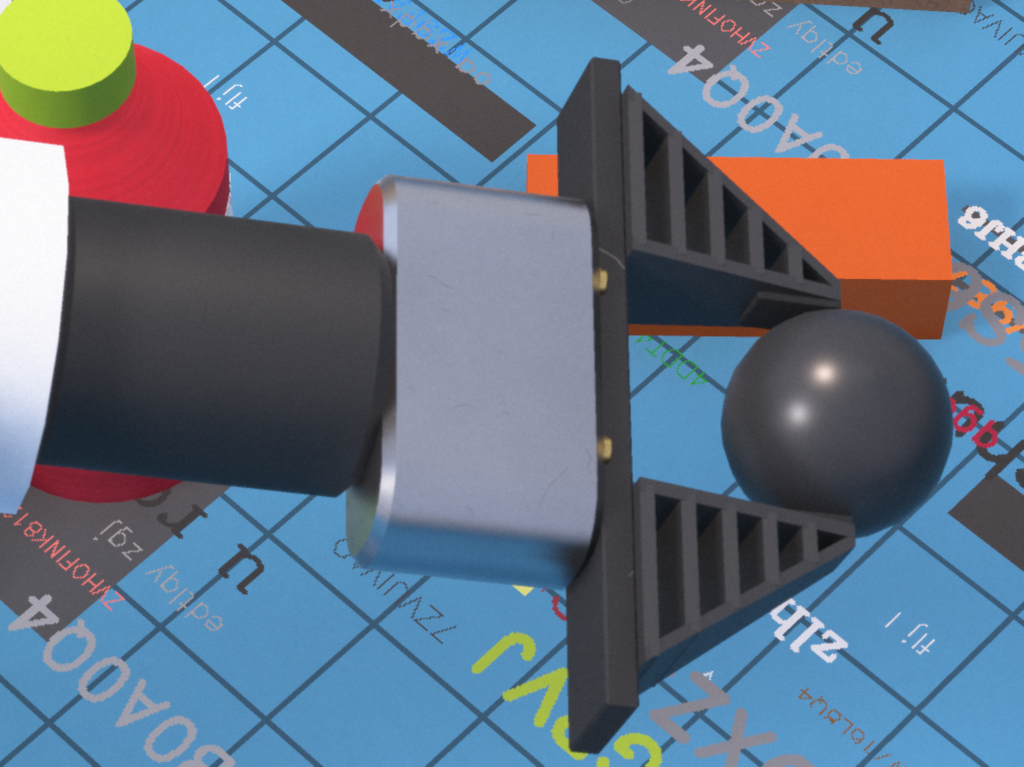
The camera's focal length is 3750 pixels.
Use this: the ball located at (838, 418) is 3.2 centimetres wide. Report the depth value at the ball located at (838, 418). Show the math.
Physical size: about 3.2 cm (given)
Endpoints: (731, 378), (948, 456)
Apparent size = sqrt((948 - 731)^2 + (456 - 378)^2) = 231 px
Distance from the camera = focal length * physical size / apparent size = 3750 * 3.2 / 231 = 51.9 cm
